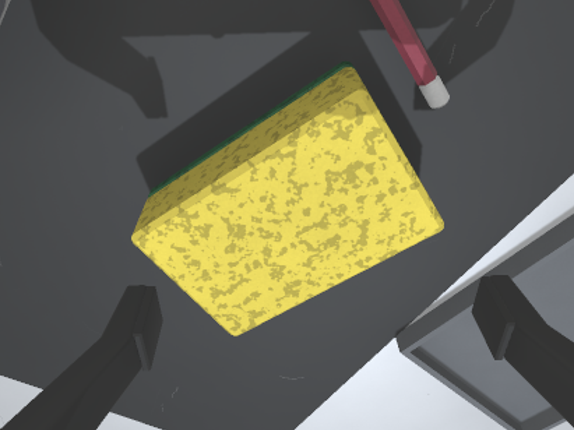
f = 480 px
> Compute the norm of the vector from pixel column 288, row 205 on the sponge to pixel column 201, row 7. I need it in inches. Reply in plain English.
It comes to 2.7 in.
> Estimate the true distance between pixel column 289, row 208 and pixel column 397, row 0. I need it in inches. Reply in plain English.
Around 2.8 in.
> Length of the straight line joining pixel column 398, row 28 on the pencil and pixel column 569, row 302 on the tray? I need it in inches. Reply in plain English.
6.1 in
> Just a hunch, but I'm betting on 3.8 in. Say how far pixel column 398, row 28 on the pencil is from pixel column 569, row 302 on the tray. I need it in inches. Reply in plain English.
Close to 6.1 in.
